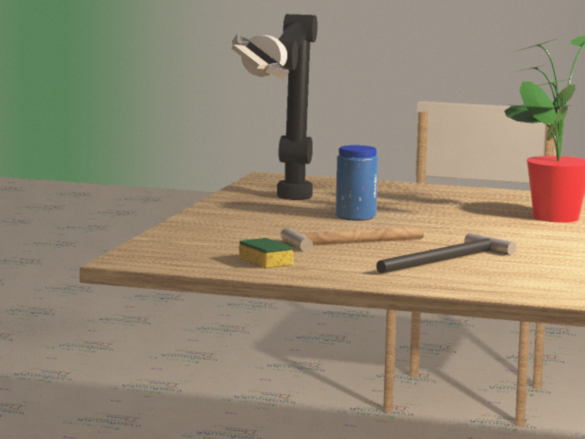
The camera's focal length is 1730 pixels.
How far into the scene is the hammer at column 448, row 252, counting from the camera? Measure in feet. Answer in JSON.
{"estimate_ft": 10.9}
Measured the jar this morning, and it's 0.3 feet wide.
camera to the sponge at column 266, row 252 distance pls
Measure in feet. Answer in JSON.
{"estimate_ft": 11.3}
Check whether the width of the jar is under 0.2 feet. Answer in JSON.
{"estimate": false}
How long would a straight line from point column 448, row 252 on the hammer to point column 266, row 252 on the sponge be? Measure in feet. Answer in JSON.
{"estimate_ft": 1.3}
